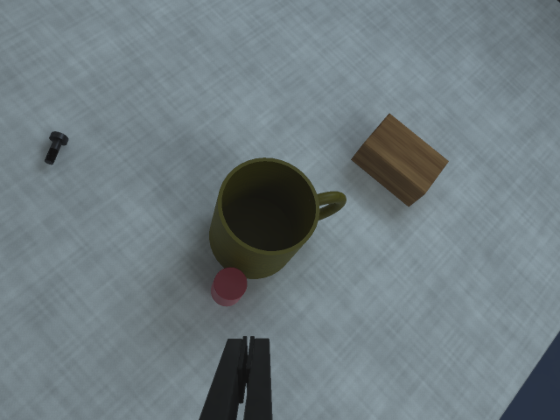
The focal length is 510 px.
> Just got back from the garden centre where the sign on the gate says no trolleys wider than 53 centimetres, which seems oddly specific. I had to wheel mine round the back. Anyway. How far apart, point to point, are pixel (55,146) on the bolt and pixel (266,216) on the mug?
19.3 centimetres
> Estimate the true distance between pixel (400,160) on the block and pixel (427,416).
23.1 centimetres
